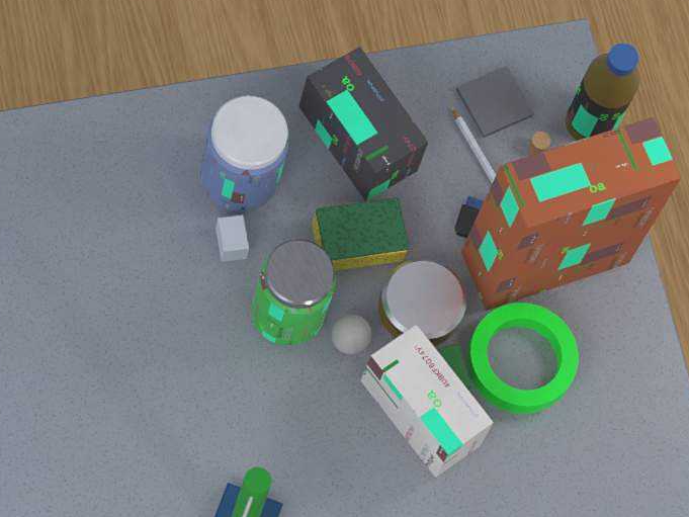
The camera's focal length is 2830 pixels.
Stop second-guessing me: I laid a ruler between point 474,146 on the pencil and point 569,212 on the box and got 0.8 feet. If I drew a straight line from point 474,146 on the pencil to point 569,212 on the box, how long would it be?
0.8 feet
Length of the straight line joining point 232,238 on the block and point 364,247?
Roughly 0.4 feet
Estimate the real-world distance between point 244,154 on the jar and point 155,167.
Roughly 0.4 feet
